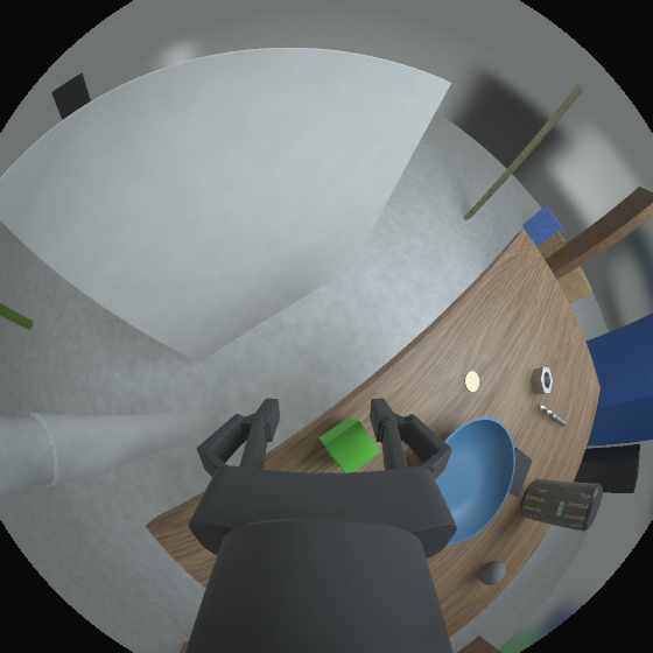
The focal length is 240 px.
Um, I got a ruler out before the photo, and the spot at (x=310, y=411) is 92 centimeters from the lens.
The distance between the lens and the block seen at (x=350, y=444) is 16 centimeters.
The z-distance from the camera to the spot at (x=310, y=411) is 92 centimeters.
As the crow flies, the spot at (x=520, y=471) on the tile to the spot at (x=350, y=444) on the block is 28 centimeters.
